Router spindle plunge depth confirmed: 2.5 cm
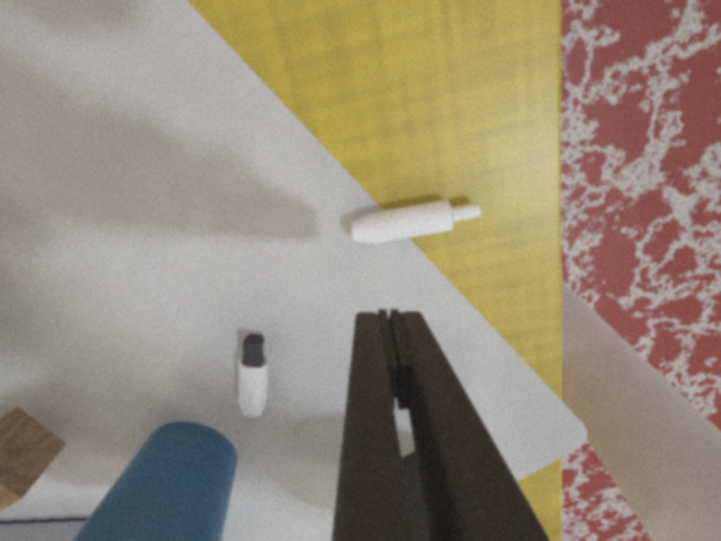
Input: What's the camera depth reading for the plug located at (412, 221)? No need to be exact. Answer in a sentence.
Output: The plug located at (412, 221) sits about 14 cm away.
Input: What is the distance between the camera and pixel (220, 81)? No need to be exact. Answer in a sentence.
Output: It's roughly 13 cm from the lens.
